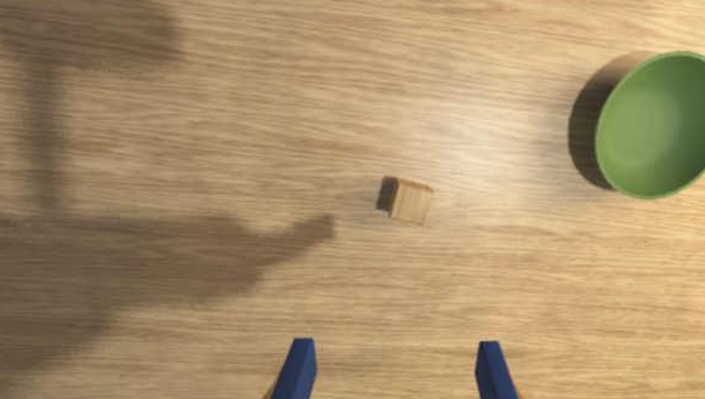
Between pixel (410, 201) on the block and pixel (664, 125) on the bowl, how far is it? 21.9 cm
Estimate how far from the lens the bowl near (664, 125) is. 26.4 cm
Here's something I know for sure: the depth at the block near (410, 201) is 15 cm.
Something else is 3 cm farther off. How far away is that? 18 cm
